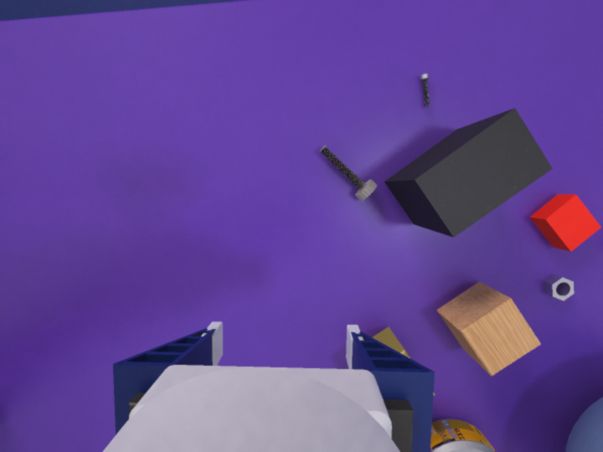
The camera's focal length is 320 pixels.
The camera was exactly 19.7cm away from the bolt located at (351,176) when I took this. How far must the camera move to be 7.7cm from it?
12cm.

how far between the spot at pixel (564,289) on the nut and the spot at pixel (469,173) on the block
13.1cm.

